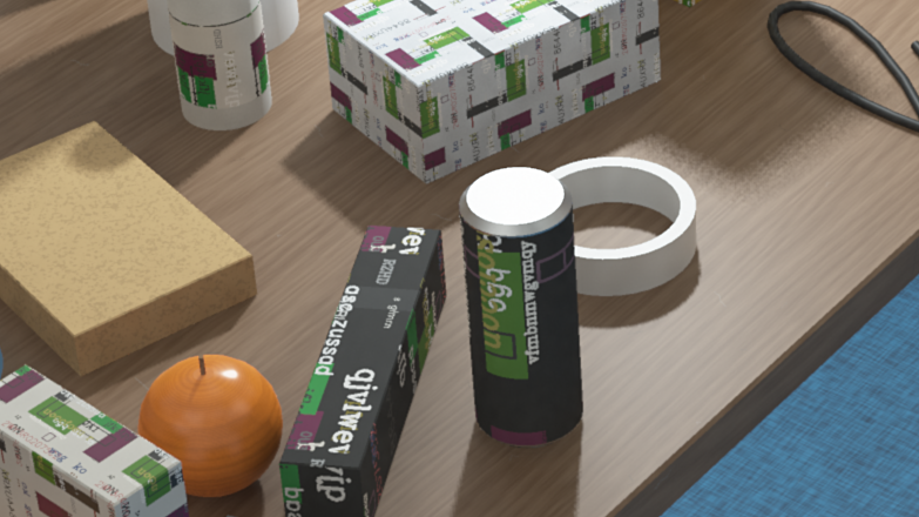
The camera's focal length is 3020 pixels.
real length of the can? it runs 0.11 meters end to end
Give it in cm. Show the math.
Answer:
Physical size ≈ 11.0 cm, as given
There's nothing to calculate: the length is 11.0 cm.
